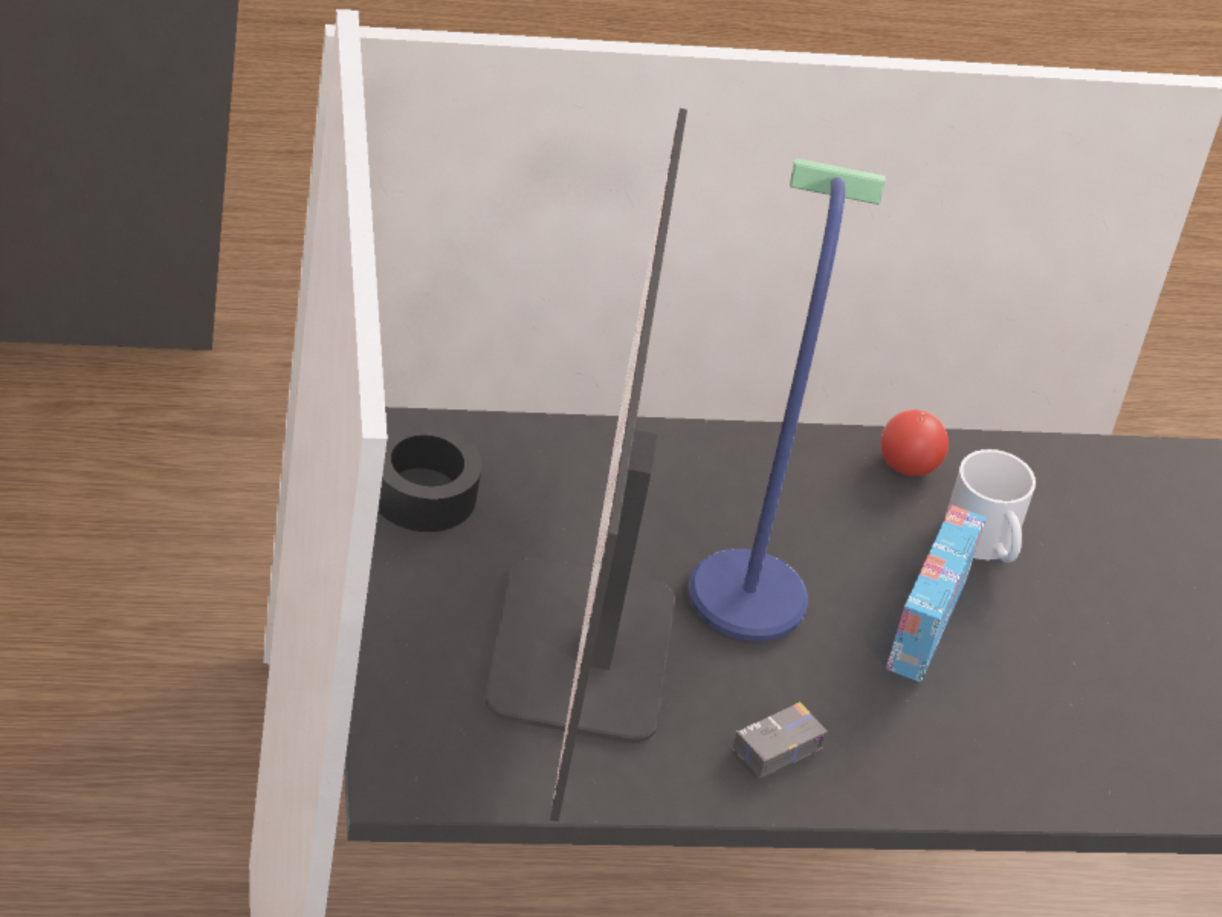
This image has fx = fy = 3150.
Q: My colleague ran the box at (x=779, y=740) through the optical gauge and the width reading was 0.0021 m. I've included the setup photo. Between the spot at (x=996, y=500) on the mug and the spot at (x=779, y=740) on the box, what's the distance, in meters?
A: Roughly 0.39 m.
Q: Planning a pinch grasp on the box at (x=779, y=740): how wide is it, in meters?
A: That 0.0021 m doesn't fit this picture. I'd estimate 0.05 m.
